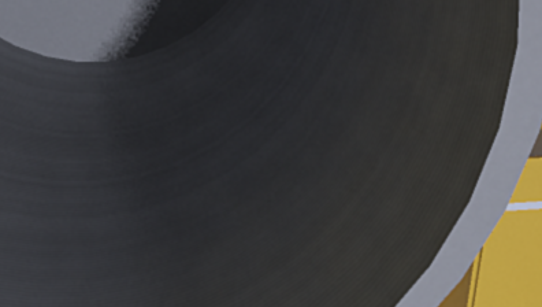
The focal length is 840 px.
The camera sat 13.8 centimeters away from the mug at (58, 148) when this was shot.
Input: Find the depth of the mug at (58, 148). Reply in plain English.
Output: The mug at (58, 148) sits 13.8 centimeters from the camera.
